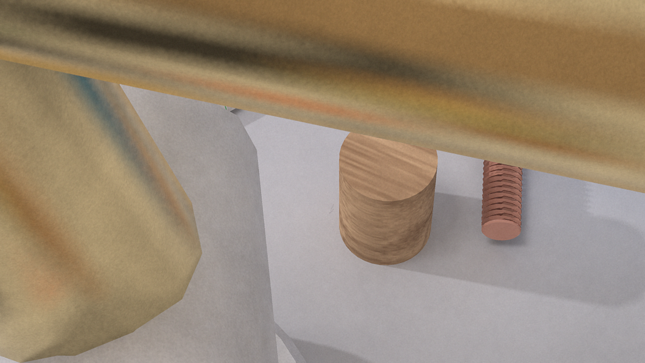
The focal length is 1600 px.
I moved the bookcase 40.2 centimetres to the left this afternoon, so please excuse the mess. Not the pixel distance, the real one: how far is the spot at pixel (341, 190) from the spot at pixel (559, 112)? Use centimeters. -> About 29.4 centimetres, straight-line.
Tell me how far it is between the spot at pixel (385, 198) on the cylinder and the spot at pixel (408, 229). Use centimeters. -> roughly 2.6 centimetres
